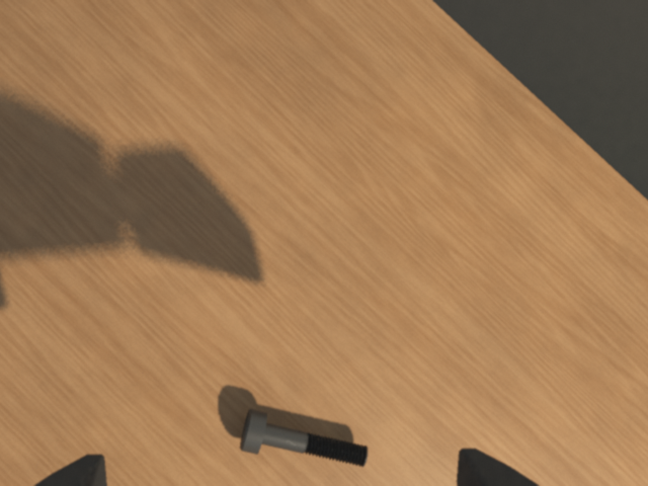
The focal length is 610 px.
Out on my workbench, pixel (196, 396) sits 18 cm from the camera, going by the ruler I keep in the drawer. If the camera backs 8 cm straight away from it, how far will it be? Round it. It works out to 26 cm.
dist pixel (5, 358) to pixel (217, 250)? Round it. A straight line from pixel (5, 358) to pixel (217, 250) would be 7 cm long.
